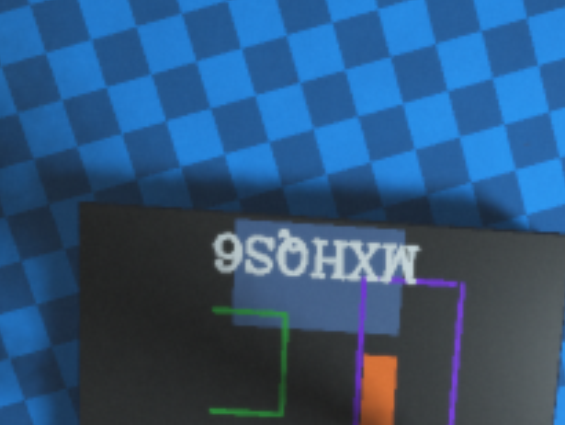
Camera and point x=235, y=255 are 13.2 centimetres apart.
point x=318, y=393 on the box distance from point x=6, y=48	12.8 centimetres
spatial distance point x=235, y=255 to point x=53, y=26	8.7 centimetres
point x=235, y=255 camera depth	13.2 centimetres
